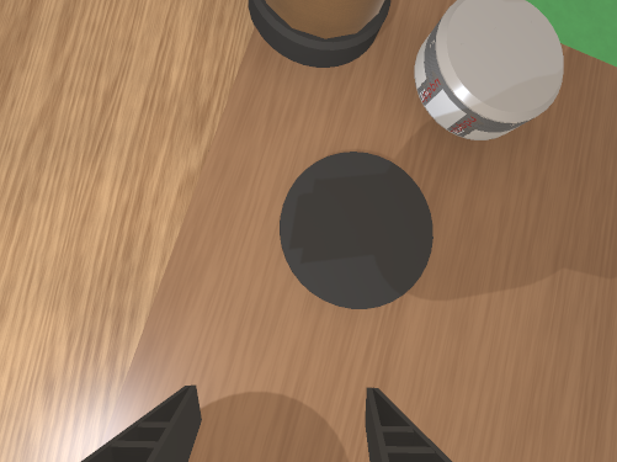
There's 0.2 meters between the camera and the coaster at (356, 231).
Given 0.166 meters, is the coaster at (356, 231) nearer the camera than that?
nope
